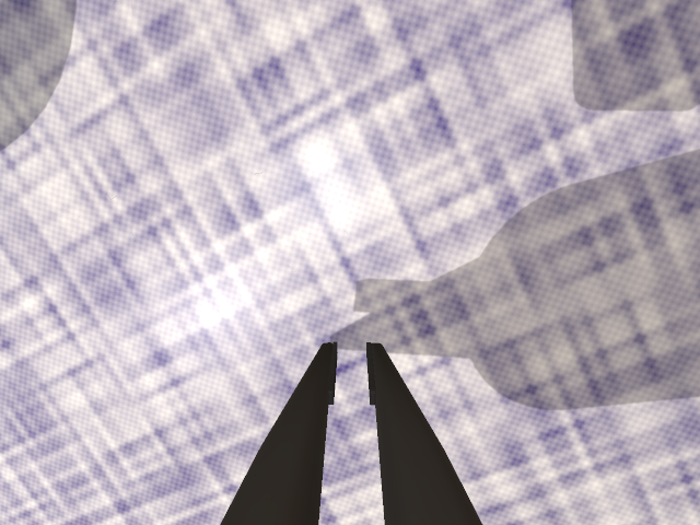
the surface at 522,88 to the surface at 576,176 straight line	1 in
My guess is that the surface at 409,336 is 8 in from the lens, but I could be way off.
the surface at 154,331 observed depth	4 in
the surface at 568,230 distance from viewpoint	3 in
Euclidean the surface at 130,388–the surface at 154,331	1 in
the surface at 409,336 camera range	4 in
